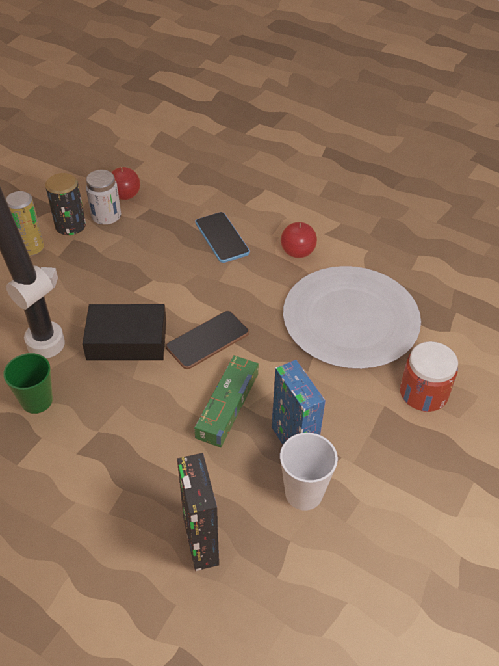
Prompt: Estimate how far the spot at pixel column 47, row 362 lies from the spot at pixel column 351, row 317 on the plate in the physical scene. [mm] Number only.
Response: 583

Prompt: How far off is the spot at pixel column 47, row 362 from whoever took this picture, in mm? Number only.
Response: 1317

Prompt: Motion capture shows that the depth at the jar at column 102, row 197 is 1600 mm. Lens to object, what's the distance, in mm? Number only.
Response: 1600

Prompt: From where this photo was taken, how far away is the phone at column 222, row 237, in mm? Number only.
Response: 1629

